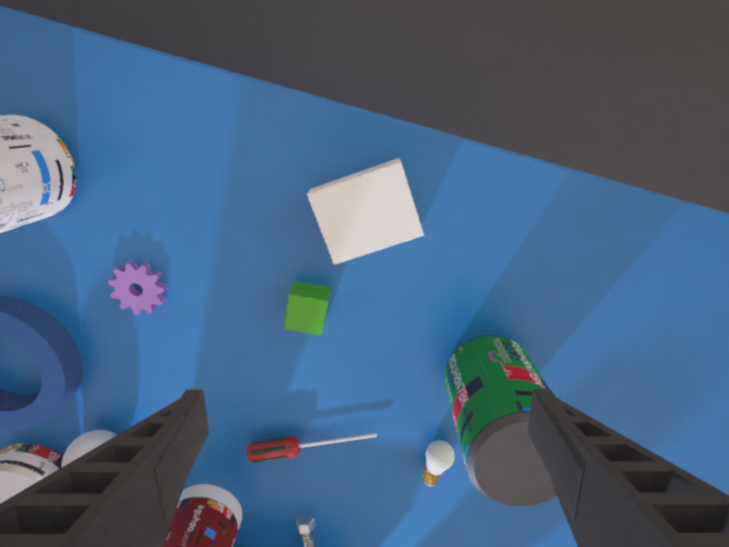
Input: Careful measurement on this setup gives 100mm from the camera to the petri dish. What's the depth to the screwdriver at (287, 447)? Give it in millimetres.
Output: It's roughly 407mm from the lens.
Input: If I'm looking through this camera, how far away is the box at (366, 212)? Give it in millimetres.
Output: Close to 327mm.
